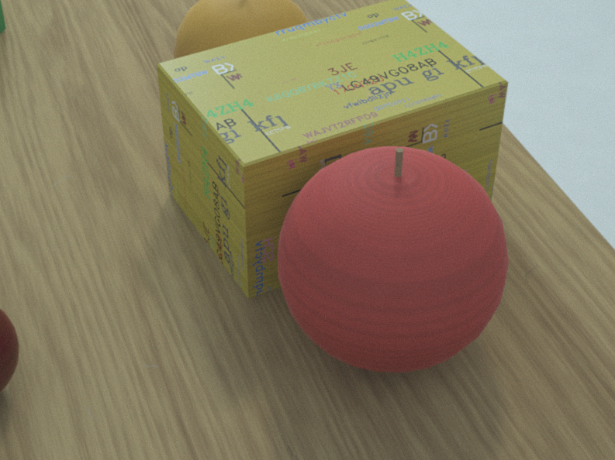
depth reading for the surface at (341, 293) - 36.7 centimetres
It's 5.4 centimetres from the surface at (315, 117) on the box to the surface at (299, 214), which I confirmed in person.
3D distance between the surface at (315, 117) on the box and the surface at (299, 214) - 5.4 centimetres
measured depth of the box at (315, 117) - 43.6 centimetres
